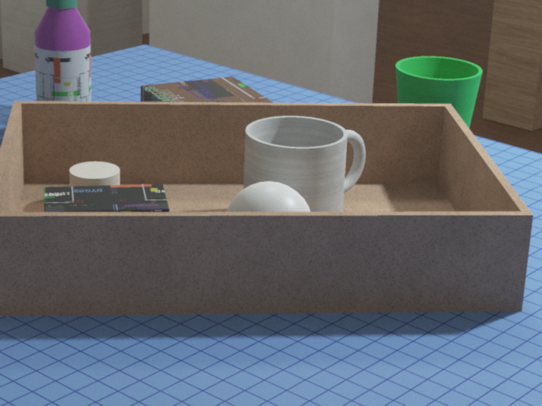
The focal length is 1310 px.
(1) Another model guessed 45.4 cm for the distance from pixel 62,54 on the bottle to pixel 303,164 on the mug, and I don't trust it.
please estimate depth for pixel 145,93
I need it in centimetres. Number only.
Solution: 132.9
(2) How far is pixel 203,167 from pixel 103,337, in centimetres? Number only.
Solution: 29.8
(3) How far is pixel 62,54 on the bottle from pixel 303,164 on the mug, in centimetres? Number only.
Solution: 36.1
